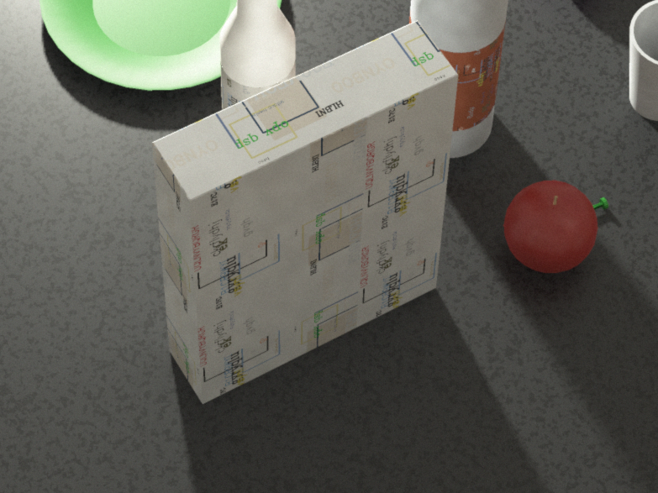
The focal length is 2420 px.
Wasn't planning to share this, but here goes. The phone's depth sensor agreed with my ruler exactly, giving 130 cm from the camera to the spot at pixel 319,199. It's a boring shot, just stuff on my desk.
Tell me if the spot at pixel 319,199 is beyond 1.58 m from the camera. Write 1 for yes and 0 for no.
0

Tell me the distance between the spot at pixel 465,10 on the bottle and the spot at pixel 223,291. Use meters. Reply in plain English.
Taking depth into account, the spot at pixel 465,10 on the bottle and the spot at pixel 223,291 are 0.22 m apart.

